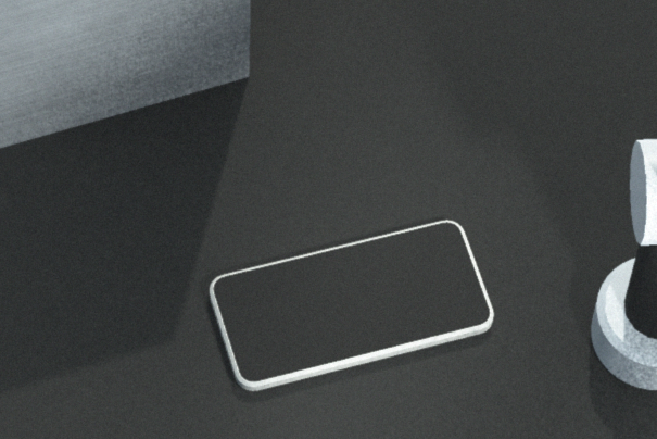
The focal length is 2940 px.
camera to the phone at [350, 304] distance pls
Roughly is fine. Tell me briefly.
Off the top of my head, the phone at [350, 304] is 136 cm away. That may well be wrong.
Maybe 159 cm.

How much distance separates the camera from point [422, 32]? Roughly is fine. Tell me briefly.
Around 169 cm.

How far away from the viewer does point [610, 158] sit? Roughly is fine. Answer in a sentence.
Its depth is about 165 cm.

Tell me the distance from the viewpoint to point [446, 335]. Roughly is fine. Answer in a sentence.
That's 158 cm.

